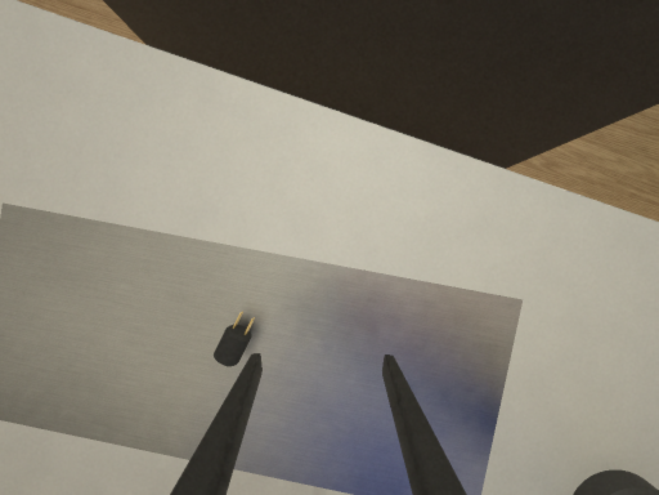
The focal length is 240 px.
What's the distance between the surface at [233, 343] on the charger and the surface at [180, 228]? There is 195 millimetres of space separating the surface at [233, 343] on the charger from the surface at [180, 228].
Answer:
195 millimetres
